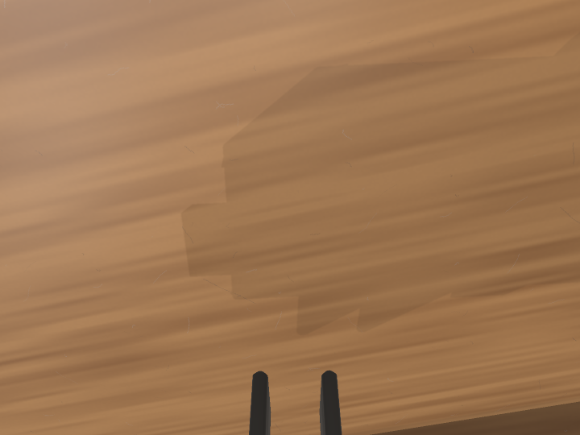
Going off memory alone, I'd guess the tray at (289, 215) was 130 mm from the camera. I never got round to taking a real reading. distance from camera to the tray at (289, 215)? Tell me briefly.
The distance from the camera to the tray at (289, 215) is 109 mm.
